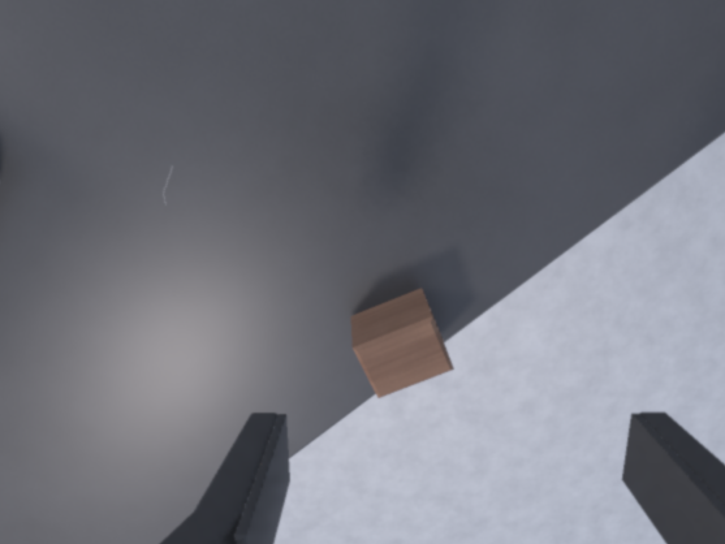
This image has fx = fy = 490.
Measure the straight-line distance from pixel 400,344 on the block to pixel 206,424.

8.1 centimetres

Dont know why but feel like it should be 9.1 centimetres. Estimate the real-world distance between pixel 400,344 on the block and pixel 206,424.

8.1 centimetres

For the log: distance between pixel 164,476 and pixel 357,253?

11.3 centimetres

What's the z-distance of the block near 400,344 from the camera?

14.2 centimetres

